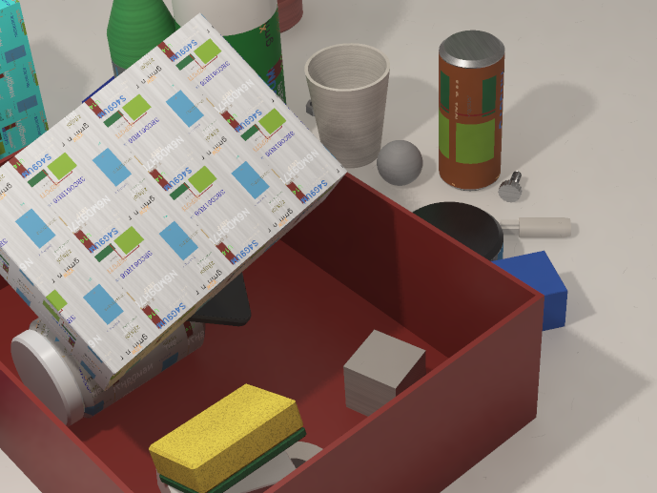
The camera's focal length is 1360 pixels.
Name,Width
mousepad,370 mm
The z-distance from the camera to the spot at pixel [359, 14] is 1411 mm.
